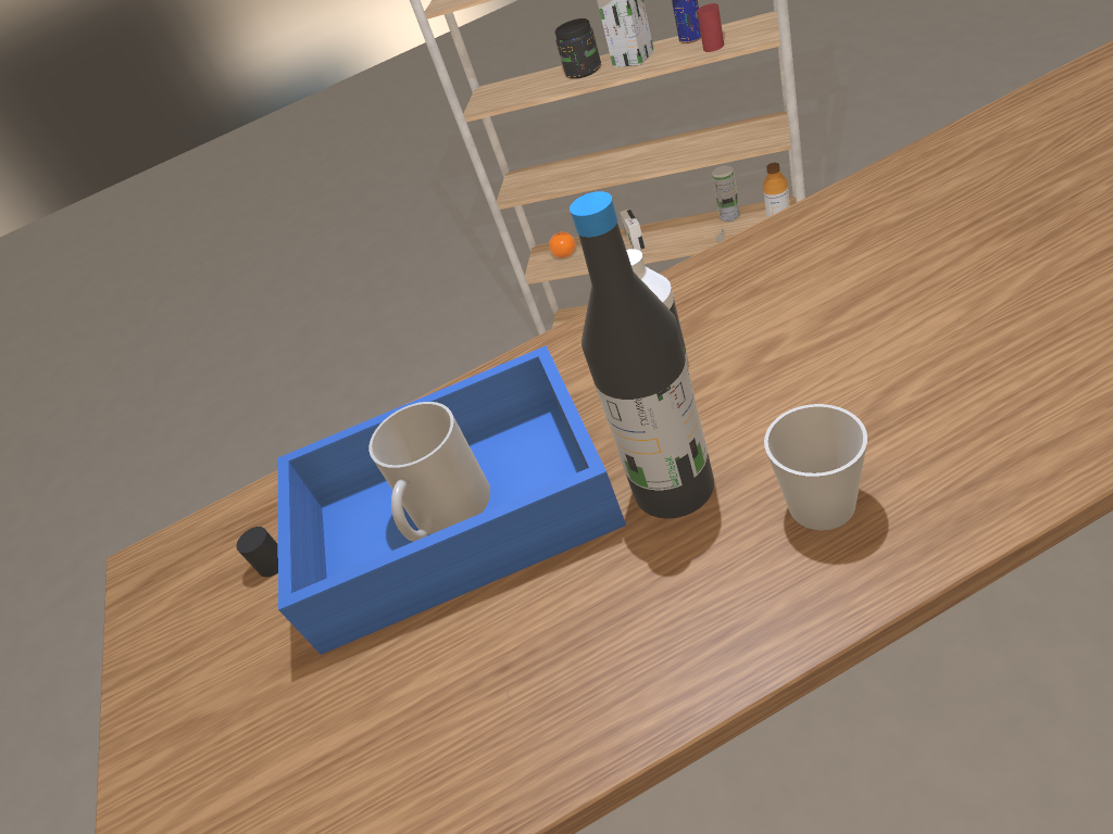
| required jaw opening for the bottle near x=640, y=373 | 2.9 inches. |
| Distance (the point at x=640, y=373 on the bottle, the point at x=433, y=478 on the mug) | 9.2 inches. |
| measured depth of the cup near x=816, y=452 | 26.9 inches. |
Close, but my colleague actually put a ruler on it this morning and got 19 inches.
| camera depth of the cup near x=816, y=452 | 19 inches. |
